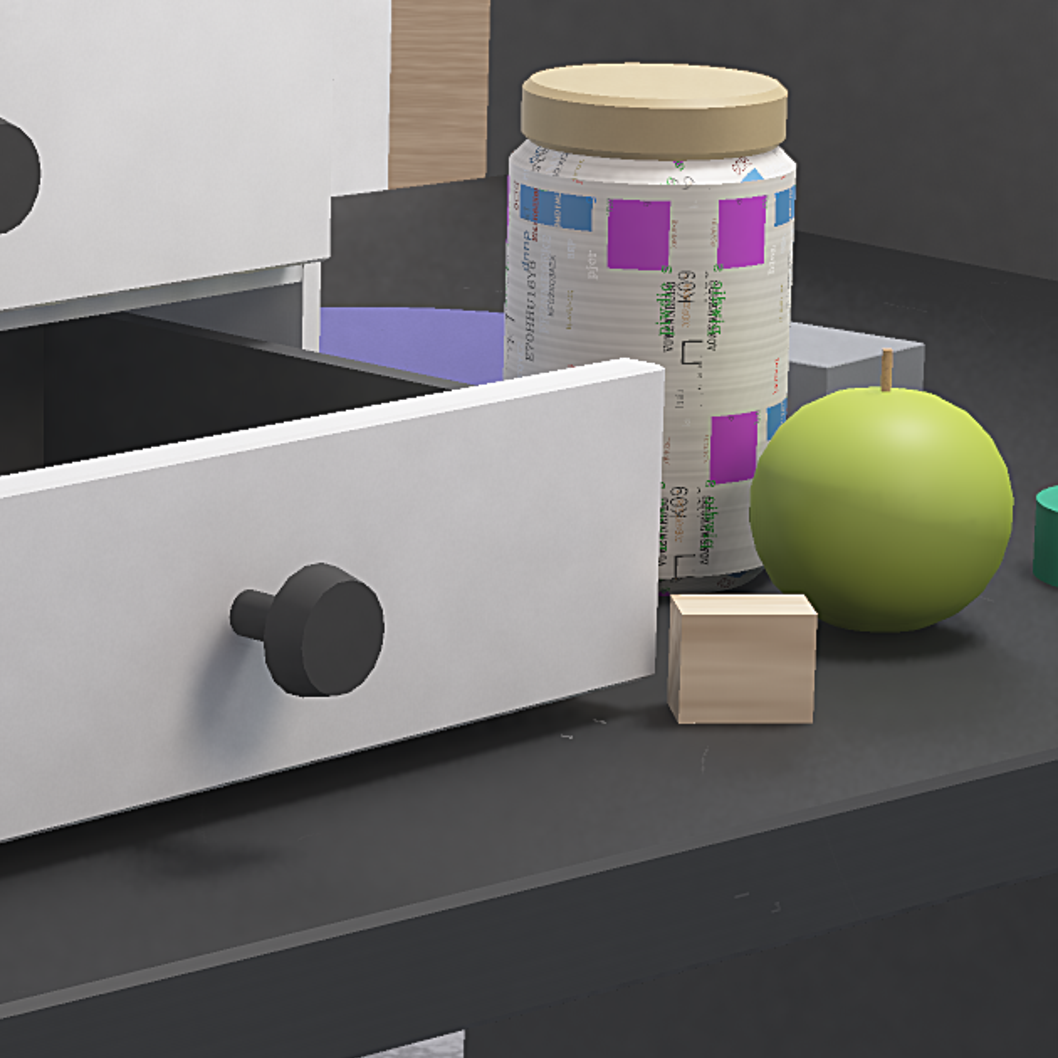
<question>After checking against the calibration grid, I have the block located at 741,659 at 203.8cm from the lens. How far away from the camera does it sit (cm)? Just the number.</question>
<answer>203.8</answer>
